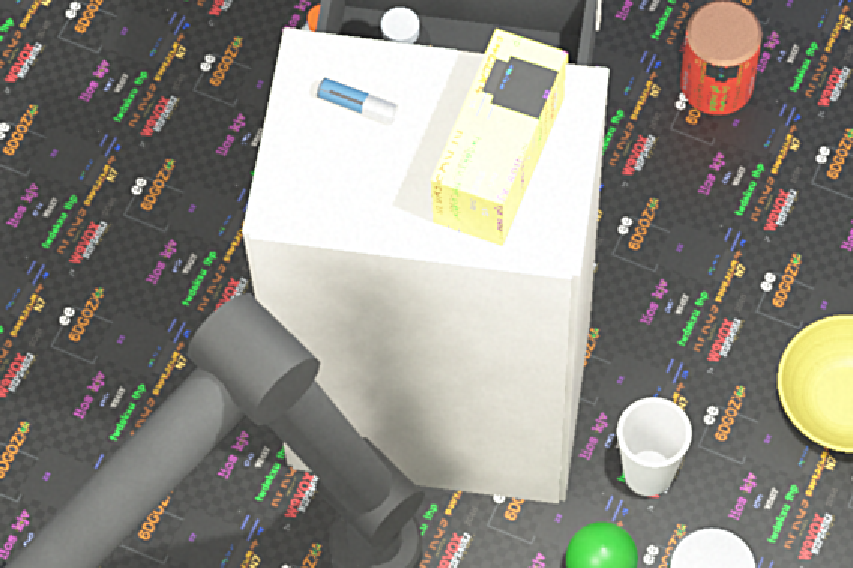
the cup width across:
0.2ft
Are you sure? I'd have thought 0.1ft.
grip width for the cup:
0.2ft
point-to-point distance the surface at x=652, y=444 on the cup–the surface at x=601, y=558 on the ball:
0.5ft
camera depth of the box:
7ft
